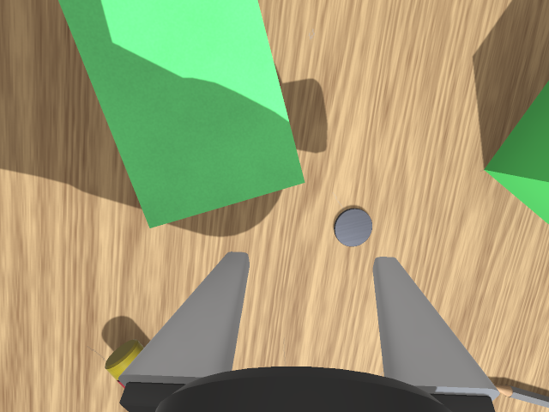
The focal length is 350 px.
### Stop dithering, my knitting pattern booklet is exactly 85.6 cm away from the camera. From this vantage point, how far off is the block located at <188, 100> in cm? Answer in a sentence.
Its depth is about 11.1 cm.

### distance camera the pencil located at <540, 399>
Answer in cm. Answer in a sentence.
Its depth is about 21.7 cm.

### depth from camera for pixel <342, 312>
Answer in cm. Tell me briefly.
About 19.3 cm from the camera.

